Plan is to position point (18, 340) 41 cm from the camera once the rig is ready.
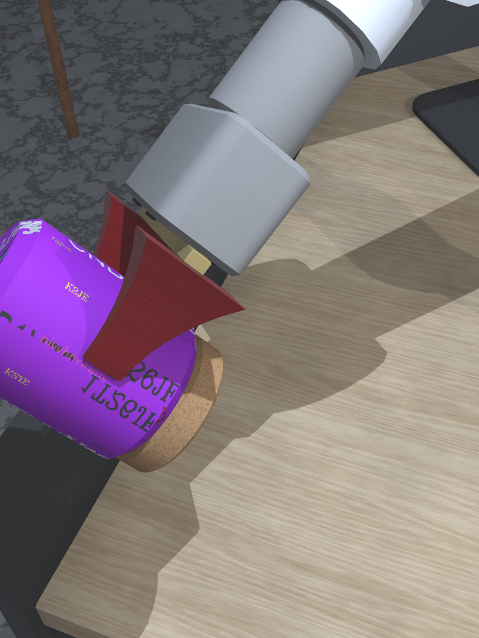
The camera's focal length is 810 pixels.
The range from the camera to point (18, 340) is 30 cm.
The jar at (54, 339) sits 30 cm from the camera.
